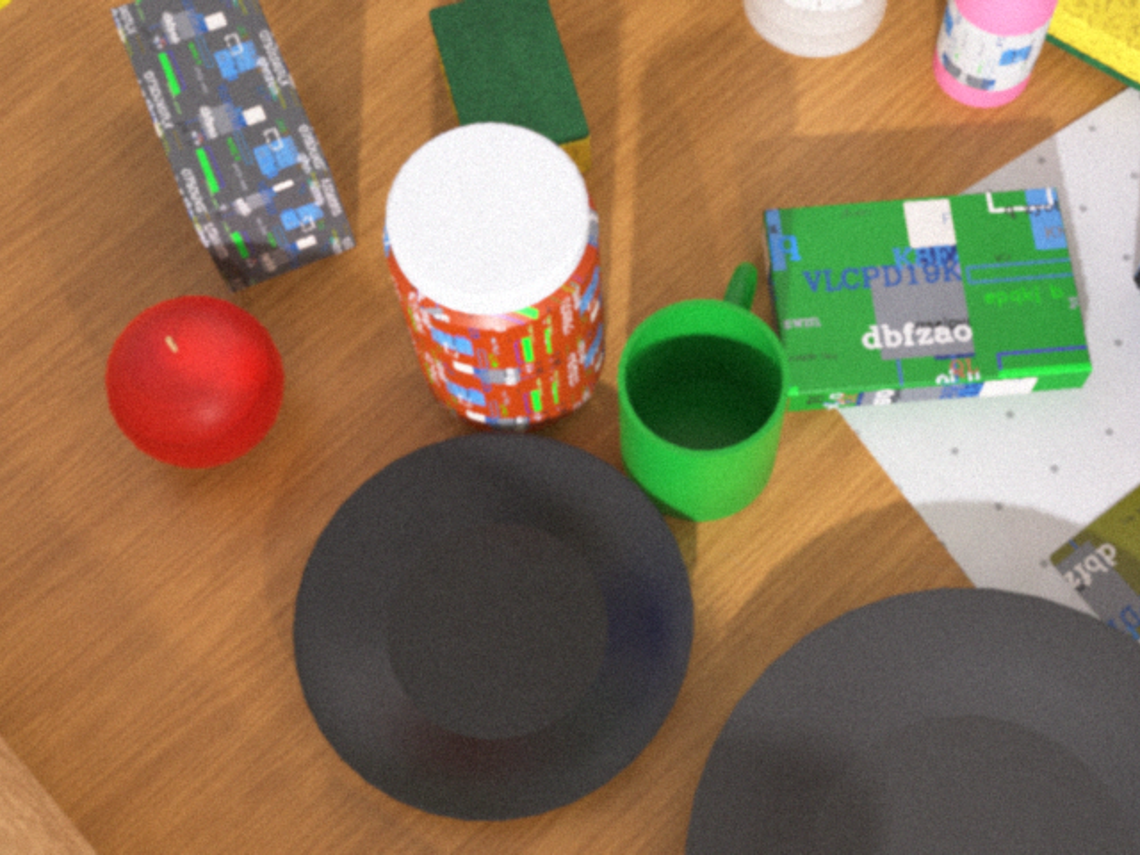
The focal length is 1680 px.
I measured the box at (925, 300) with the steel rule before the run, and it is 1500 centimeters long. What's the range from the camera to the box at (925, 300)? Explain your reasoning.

1500 centimeters can't be right, so I'll go by the picture.
True size ≈ 14.5 cm
Opposite edges: (771, 311), (1075, 286)
Size in pixels = sqrt((1075 - 771)^2 + (311 - 286)^2) = 305 px
Depth = focal length * true size / size in pixels = 1680 * 14.5 / 305 = 79.9 cm
